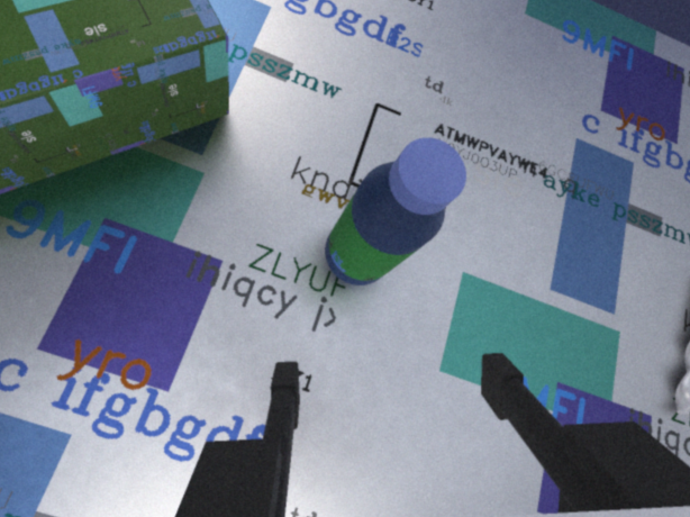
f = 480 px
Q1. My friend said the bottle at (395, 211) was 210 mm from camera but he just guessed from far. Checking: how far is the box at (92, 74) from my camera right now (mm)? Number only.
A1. 231

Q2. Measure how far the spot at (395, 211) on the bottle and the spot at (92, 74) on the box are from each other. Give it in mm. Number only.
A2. 159

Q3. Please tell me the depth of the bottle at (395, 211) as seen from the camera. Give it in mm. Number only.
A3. 214

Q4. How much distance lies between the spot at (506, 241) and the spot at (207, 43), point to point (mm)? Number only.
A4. 233

